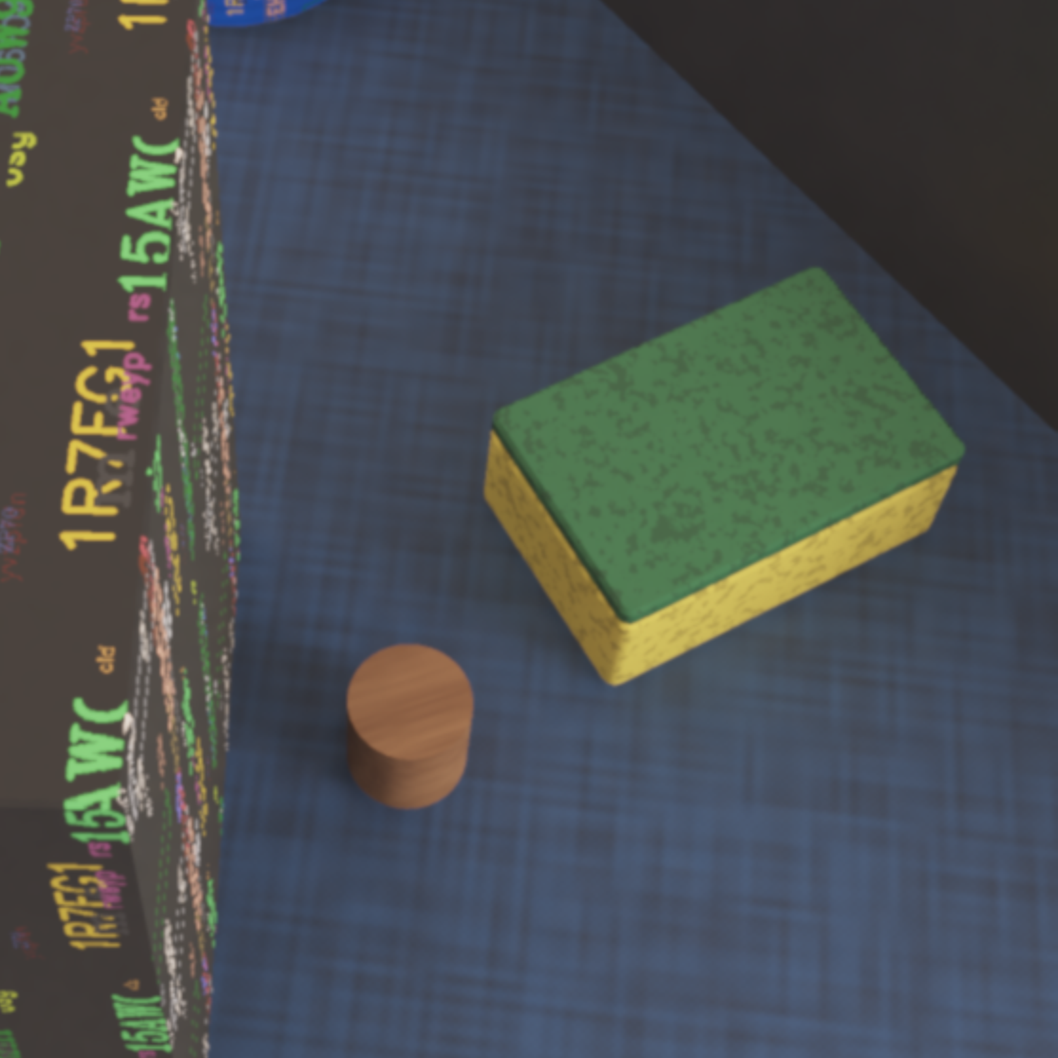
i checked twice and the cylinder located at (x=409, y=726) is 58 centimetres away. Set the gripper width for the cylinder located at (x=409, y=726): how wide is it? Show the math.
Depth: about 58.0 cm (as stated)
Edges: (349, 724), (470, 729)
Apparent size = sqrt((470 - 349)^2 + (729 - 724)^2) = 121 px
Focal length: about 2210 px
Actual size = depth * apparent size / focal length = 58.0 * 121 / 2210 = 3.2 cm
